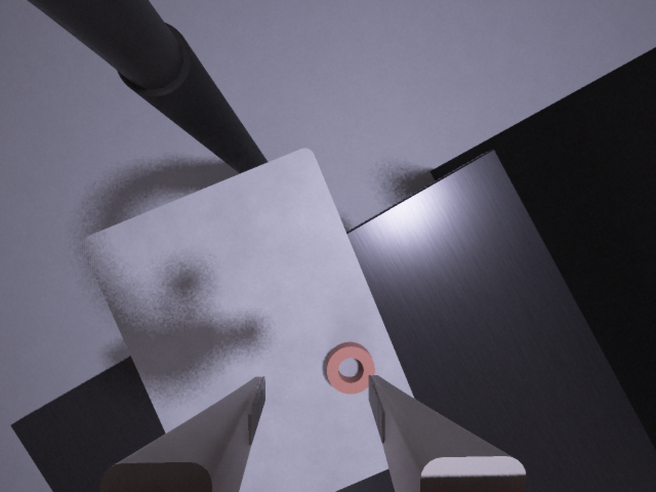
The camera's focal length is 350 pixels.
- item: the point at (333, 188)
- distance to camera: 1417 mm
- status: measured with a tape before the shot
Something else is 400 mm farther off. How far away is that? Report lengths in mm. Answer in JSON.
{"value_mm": 1817}

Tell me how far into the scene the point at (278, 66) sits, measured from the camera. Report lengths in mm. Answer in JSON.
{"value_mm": 1392}

